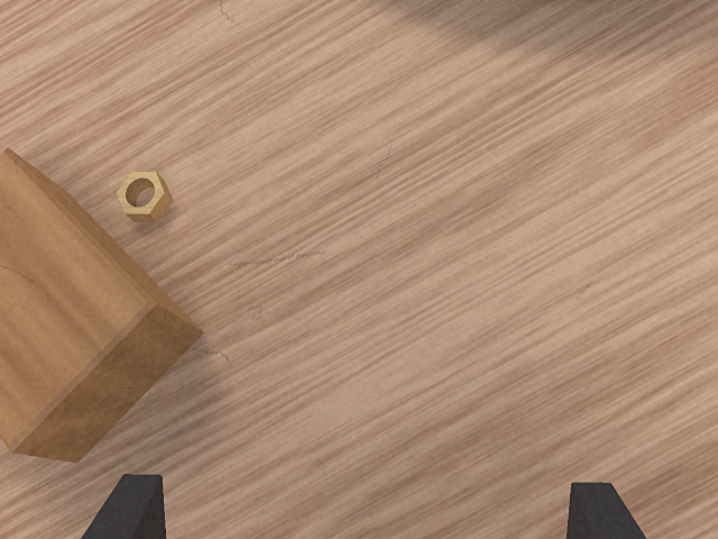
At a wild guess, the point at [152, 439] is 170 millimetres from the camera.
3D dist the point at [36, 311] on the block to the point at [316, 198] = 79 millimetres.
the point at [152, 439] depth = 223 millimetres.
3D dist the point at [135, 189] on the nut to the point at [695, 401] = 159 millimetres.
